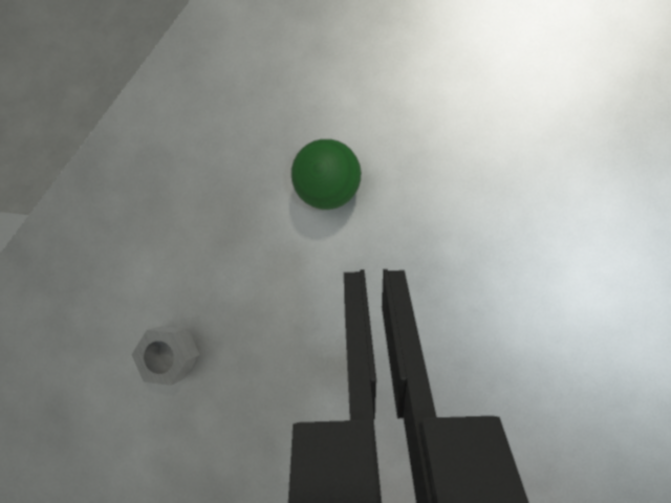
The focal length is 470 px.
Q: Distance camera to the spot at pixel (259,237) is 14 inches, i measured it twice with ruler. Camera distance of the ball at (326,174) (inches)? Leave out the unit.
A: 11.7
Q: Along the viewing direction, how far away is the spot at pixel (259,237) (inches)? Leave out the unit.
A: 14
